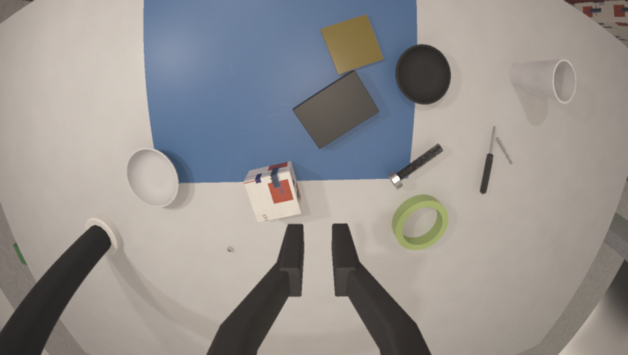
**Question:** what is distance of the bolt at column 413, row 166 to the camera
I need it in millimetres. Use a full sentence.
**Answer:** In camera coordinates, the bolt at column 413, row 166 has a depth of 393 millimetres.

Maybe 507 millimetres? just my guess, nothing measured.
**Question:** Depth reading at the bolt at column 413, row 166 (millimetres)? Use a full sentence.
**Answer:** Along the camera's viewing axis, the bolt at column 413, row 166 is 393 millimetres out.

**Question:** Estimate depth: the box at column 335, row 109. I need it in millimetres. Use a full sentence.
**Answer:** Relative to the camera, the box at column 335, row 109 sits at a depth of 358 millimetres.

